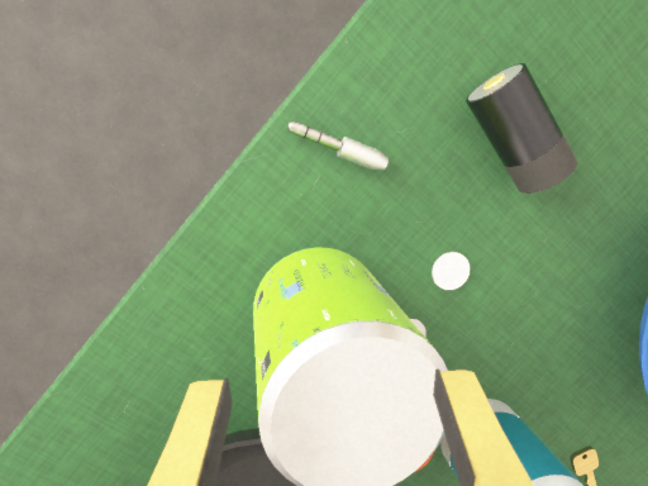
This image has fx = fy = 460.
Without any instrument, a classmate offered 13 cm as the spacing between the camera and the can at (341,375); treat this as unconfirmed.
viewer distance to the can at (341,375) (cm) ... 16
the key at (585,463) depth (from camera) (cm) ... 33
